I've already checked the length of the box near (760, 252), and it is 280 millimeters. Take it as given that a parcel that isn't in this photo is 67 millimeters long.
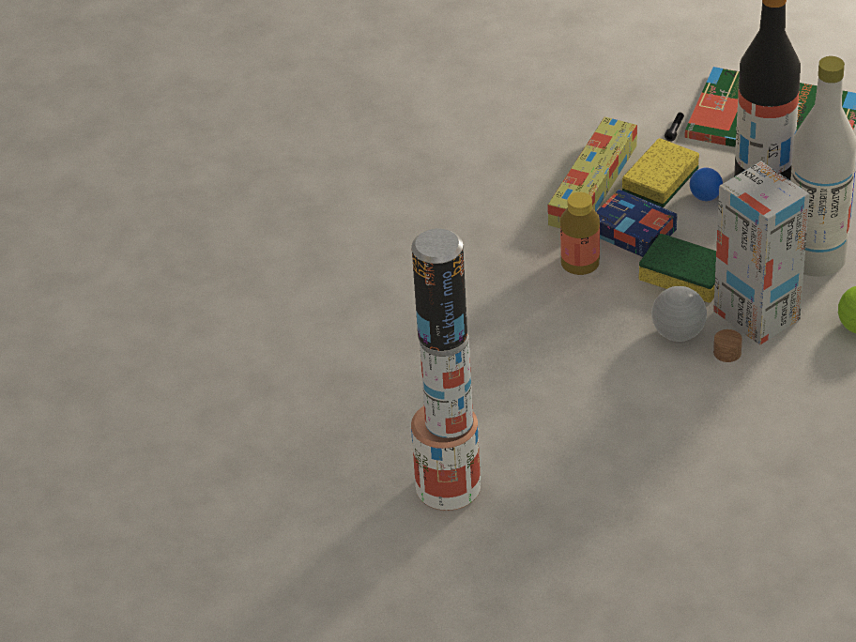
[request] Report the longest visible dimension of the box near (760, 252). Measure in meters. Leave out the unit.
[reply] 0.28
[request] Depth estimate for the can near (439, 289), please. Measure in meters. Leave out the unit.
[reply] 3.26
